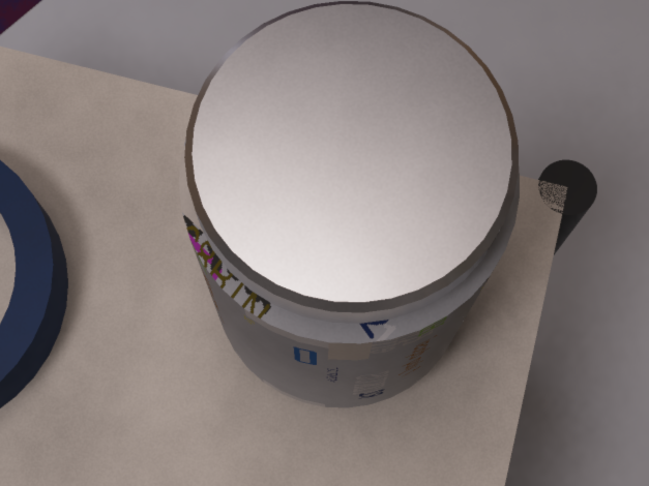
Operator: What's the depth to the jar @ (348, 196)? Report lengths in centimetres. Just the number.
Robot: 25.5
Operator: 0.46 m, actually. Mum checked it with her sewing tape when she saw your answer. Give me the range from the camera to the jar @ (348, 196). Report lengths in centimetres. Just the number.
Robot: 46
